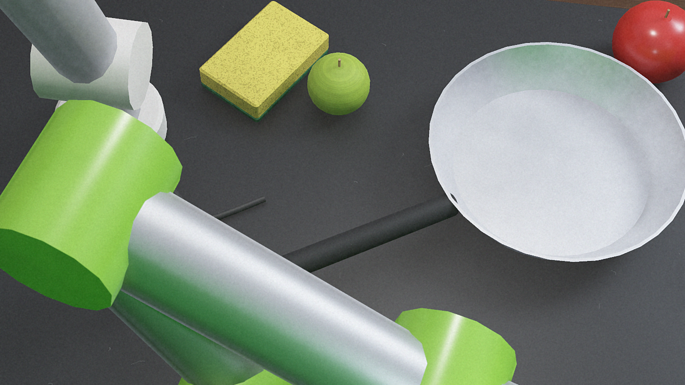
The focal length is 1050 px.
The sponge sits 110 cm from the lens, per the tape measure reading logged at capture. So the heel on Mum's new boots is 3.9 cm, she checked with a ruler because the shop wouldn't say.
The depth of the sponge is 110 cm.
